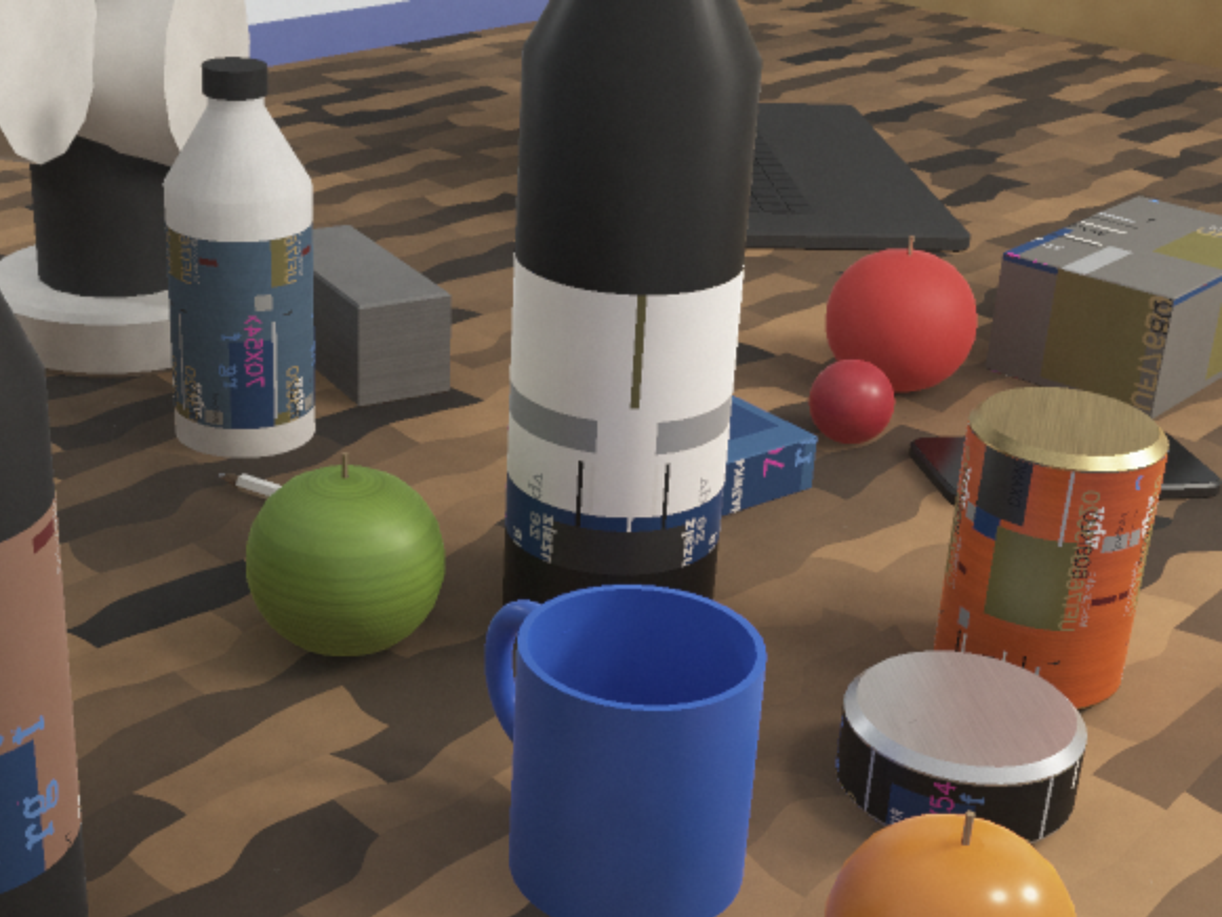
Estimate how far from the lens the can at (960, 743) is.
about 64.5 cm
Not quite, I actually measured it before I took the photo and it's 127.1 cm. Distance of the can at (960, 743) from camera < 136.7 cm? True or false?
true
